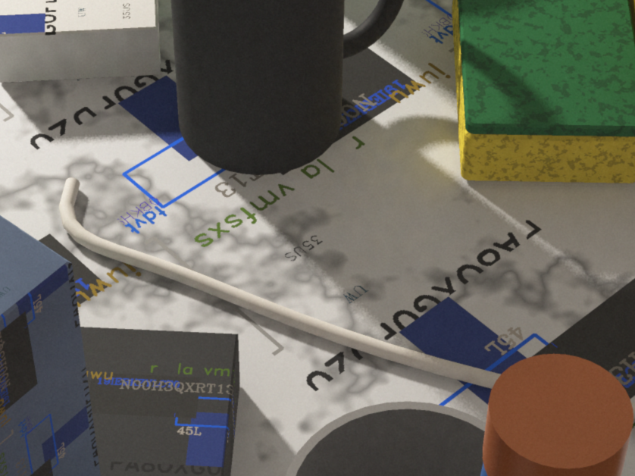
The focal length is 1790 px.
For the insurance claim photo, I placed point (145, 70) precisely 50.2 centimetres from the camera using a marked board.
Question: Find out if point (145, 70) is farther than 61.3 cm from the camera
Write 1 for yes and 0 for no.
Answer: 0

